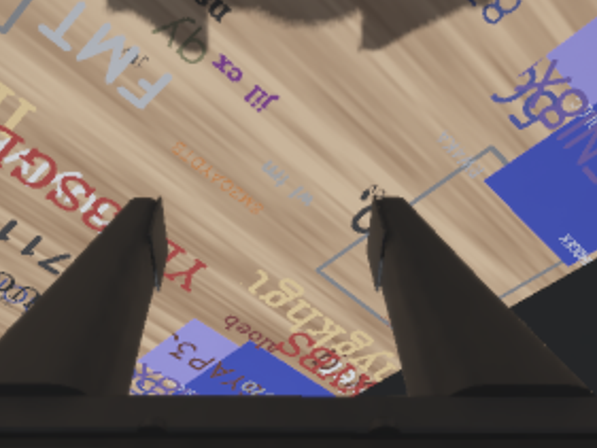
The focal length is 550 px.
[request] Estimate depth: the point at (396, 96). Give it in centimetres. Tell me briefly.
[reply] Approximately 20.8 centimetres.
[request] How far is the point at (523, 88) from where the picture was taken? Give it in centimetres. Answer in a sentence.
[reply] The depth is 20.9 centimetres.
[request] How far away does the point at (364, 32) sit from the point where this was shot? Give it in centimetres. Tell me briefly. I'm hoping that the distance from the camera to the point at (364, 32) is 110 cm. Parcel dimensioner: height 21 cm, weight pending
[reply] 19.1 centimetres.
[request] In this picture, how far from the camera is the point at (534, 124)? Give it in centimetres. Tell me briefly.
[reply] 21.9 centimetres or so.
